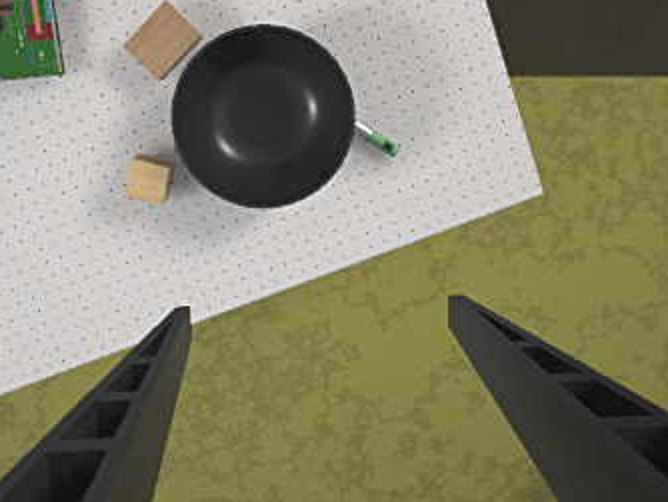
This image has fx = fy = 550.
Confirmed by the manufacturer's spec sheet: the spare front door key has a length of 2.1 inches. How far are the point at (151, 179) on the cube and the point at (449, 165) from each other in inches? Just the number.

9.8

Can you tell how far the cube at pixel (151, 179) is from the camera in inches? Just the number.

16.5

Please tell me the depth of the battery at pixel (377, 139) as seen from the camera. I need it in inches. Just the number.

17.9

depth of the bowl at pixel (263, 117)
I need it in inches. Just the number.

17.4

